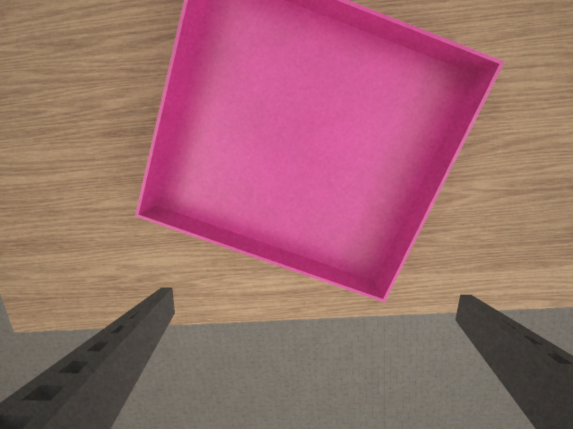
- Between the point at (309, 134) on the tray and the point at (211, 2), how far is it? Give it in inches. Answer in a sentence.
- The vector from the point at (309, 134) on the tray to the point at (211, 2) has a length of 6.7 in.
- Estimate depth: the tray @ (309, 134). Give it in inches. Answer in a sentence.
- The distance from the camera to the tray @ (309, 134) is 13.6 in.
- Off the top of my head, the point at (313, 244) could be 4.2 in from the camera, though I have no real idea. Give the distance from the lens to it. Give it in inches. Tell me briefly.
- The point at (313, 244) sits 14.9 in from the camera.
